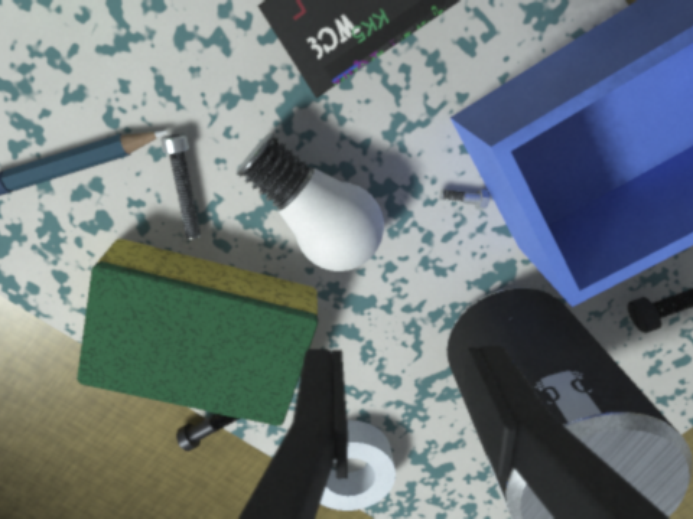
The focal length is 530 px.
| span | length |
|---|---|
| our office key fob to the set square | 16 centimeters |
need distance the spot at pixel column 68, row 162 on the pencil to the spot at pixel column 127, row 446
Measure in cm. Approximately 18.7cm
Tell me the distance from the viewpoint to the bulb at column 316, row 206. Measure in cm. Approximately 23.6cm
